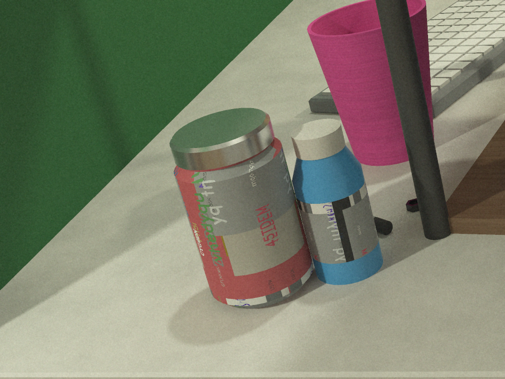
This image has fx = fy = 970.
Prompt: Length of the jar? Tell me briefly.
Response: The longest visible dimension of the jar is 120 mm.

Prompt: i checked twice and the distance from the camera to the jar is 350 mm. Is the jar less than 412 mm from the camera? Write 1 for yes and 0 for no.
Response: 1

